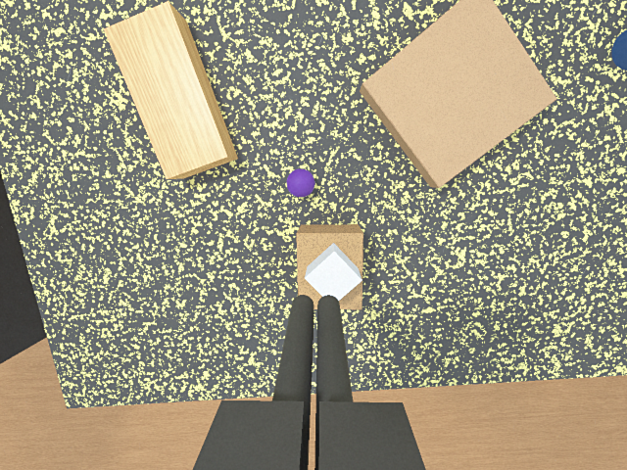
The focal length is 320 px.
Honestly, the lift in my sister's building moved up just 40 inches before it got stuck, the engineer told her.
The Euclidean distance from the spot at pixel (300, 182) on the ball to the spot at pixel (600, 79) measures 10.5 inches.
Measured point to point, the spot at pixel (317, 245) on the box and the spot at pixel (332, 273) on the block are 1.4 inches apart.
